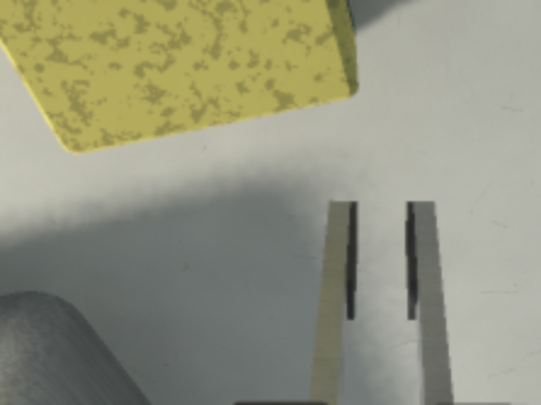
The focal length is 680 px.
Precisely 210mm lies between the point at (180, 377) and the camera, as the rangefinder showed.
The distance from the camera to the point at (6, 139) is 157mm.
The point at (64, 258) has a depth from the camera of 180mm.
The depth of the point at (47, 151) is 158mm.
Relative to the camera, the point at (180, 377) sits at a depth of 210mm.
